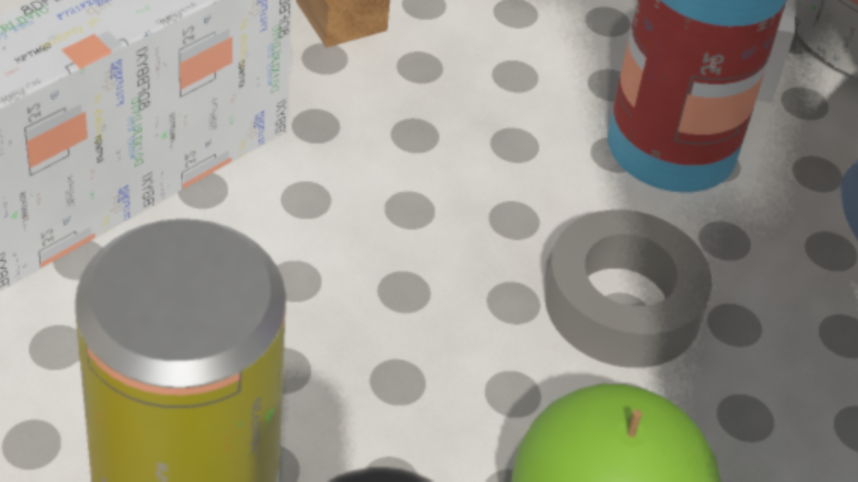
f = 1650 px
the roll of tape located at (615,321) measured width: 2.1 in
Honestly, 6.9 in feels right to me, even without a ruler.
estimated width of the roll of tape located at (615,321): 2.1 in
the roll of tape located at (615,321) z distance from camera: 21.8 in
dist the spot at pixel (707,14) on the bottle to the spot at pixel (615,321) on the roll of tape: 4.3 in
